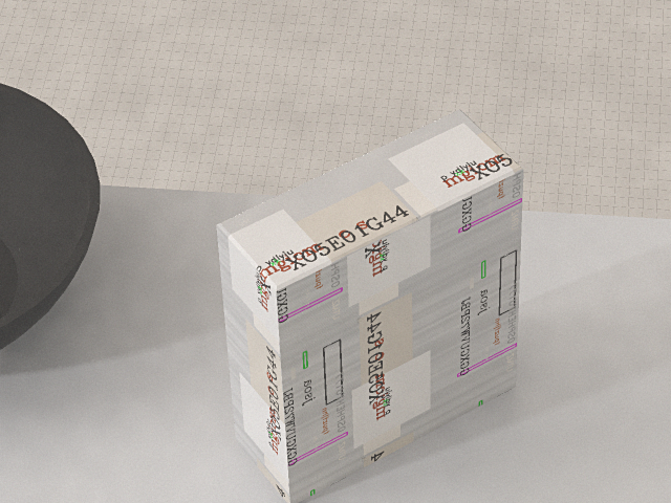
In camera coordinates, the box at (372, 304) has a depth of 63.1 cm.
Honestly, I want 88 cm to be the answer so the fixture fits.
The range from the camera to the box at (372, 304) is 63.1 cm.
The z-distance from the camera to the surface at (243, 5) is 193.8 cm.
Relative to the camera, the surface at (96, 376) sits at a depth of 70.3 cm.
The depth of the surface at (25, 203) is 73.6 cm.
